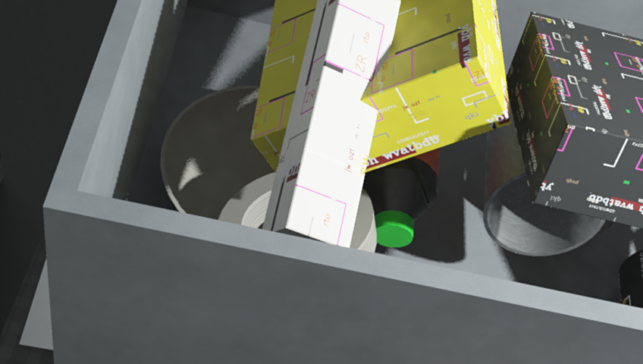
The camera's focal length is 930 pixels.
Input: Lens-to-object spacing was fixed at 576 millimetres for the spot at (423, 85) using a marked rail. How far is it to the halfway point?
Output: 288 millimetres
